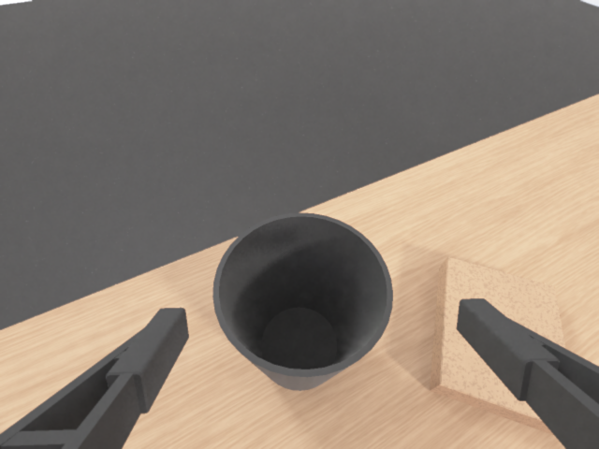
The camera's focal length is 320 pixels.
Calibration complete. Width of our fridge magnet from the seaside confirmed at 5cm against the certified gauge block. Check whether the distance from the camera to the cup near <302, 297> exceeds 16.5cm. Yes.
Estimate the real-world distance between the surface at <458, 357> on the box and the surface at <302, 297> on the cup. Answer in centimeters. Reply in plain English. The 3D distance between the surface at <458, 357> on the box and the surface at <302, 297> on the cup comes to 11.7cm.
